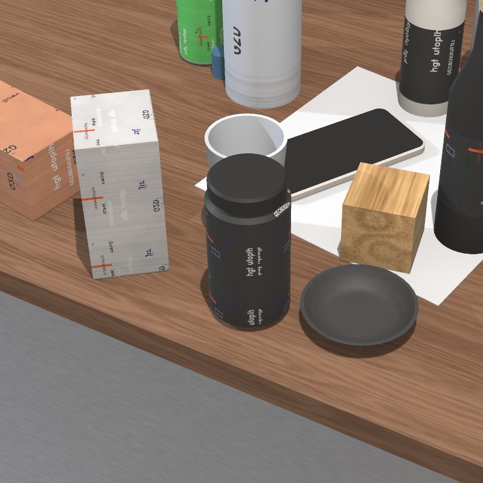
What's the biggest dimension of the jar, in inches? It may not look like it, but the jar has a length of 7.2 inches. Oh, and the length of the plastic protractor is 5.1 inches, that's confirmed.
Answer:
7.2
